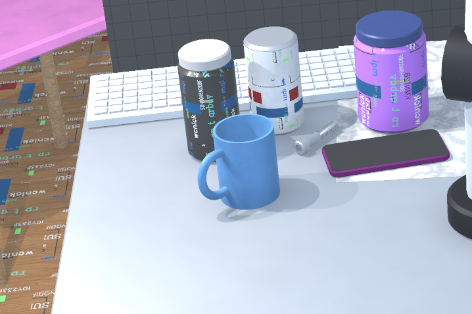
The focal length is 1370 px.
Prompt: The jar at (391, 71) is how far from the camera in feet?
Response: 5.4ft.

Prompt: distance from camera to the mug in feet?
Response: 5ft.

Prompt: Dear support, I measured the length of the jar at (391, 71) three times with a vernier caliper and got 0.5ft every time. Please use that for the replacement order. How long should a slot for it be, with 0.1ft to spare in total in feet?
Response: 0.6ft.

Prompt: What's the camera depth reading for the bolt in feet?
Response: 5.5ft.

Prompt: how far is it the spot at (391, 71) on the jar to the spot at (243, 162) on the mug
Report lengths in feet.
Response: 0.8ft.

